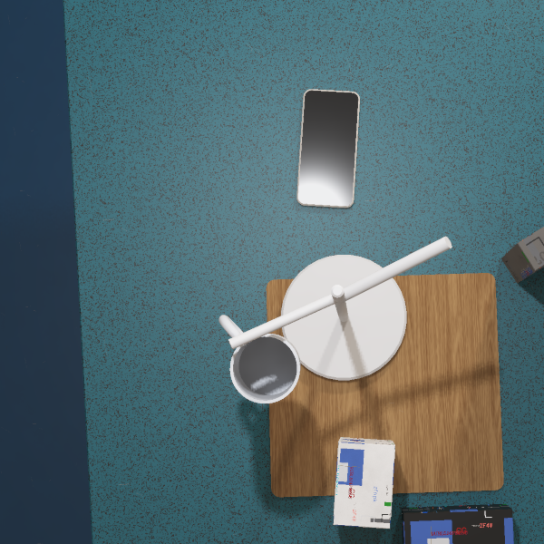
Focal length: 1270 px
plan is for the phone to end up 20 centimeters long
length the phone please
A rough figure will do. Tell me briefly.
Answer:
Maybe 15 centimeters.
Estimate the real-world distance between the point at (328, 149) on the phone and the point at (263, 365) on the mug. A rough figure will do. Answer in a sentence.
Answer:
They're about 37 centimeters apart.
